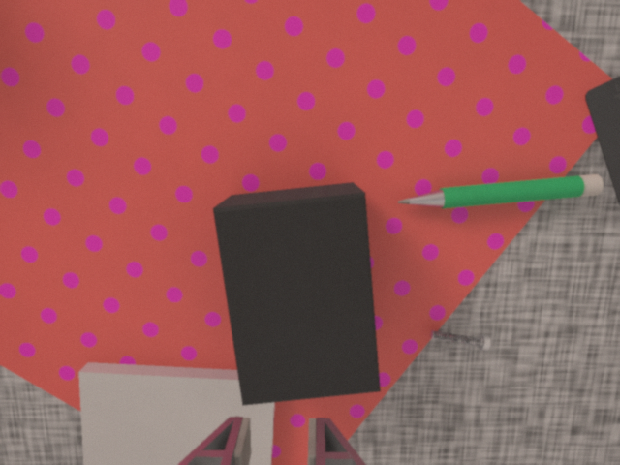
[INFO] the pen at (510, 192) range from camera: 19.2 centimeters
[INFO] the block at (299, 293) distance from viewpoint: 16.4 centimeters
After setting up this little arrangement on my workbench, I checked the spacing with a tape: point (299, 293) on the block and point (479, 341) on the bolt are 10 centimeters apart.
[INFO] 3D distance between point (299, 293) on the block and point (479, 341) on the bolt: 10 centimeters
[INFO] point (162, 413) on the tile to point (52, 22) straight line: 17.9 centimeters
